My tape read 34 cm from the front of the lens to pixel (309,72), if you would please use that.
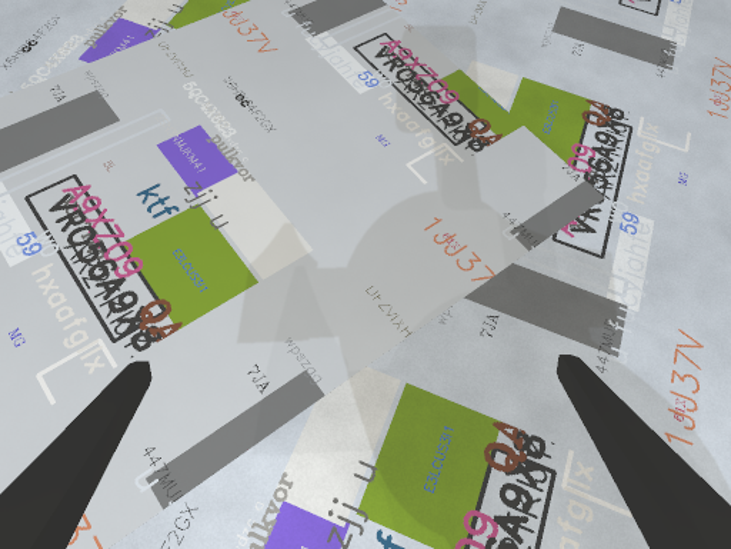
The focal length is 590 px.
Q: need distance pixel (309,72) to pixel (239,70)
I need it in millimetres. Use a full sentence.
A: The distance from pixel (309,72) to pixel (239,70) is 40 millimeters.
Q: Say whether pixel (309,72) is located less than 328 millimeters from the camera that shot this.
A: no
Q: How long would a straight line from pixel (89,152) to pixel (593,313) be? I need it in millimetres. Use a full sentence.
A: Between pixel (89,152) and pixel (593,313), the distance is 262 millimeters.
